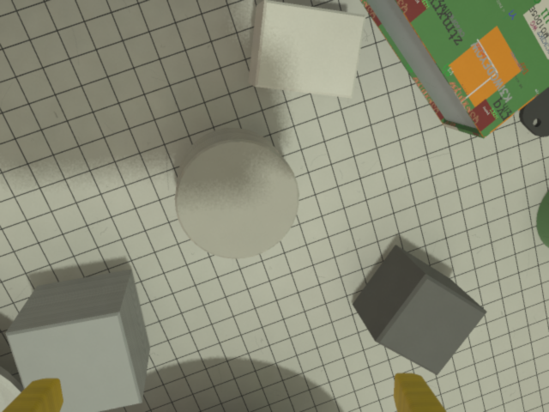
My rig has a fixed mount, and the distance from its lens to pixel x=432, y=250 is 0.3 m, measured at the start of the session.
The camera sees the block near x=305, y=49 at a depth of 0.22 m.
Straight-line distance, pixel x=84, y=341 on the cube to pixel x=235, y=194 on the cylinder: 0.09 m.
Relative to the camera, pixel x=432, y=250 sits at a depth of 0.3 m.
